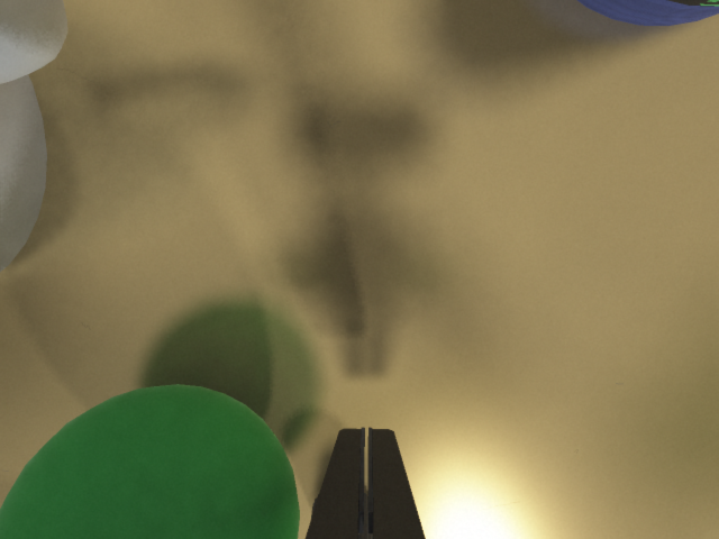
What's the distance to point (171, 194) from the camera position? 0.104 meters
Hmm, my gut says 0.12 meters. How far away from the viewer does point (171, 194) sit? 0.104 meters
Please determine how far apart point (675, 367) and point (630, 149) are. 0.057 meters
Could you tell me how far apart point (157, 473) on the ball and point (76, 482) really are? 0.012 meters
